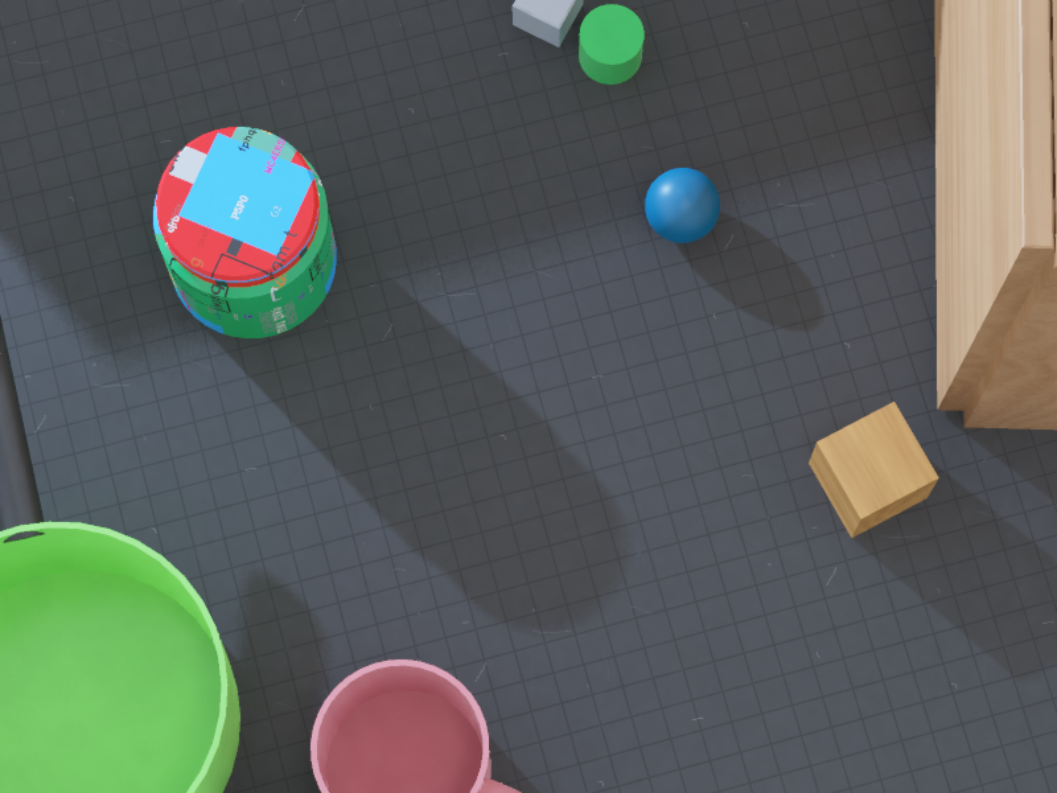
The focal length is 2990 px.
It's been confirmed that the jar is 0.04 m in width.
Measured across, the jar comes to 0.04 m.
